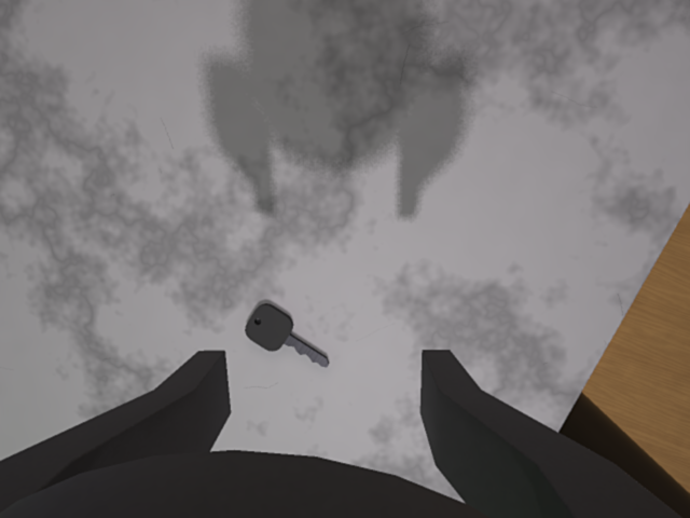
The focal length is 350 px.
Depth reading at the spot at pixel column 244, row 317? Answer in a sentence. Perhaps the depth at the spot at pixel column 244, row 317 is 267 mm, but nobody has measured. Along the camera's viewing axis, the spot at pixel column 244, row 317 is 197 mm out.
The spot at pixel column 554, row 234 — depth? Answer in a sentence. The distance between the lens and the spot at pixel column 554, row 234 is 176 mm.
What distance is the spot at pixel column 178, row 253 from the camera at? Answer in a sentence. The distance from the camera to the spot at pixel column 178, row 253 is 194 mm.
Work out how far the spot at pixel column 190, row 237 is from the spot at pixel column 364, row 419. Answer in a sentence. A straight line from the spot at pixel column 190, row 237 to the spot at pixel column 364, row 419 would be 143 mm long.
